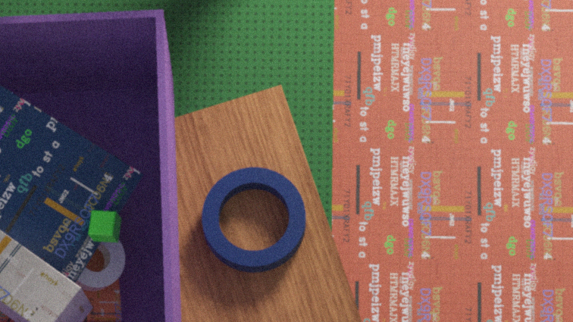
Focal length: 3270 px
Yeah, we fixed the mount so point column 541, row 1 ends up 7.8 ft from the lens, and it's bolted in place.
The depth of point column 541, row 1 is 7.8 ft.
